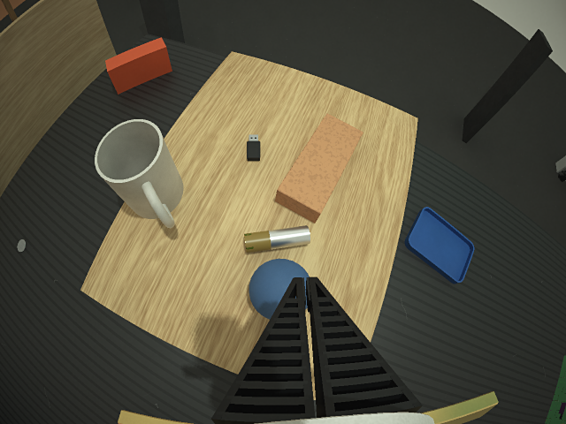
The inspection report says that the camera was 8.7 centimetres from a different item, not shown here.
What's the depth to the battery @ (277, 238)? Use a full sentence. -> The battery @ (277, 238) has a depth from the camera of 30 centimetres.
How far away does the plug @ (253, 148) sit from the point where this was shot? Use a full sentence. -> The scene depth at the plug @ (253, 148) is 35.1 centimetres.
